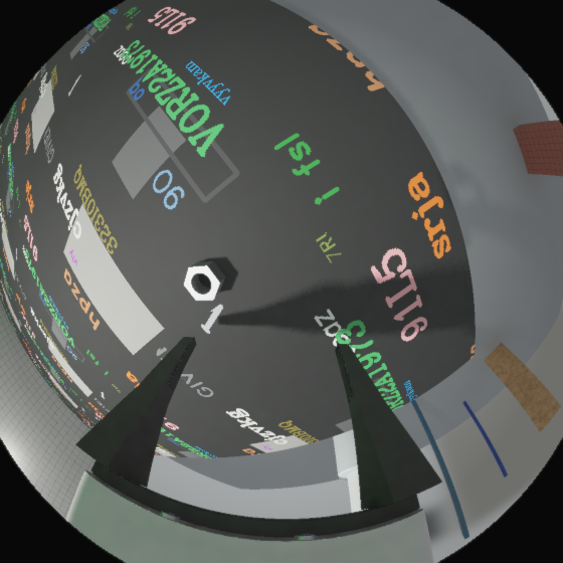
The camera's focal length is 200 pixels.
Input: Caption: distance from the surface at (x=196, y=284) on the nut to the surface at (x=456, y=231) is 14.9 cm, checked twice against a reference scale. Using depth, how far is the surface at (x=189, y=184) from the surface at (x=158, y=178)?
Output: 2 cm
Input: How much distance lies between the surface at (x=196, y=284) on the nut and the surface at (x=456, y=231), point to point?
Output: 14.9 cm
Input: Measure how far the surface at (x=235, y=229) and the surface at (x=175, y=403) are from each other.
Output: 16.7 cm
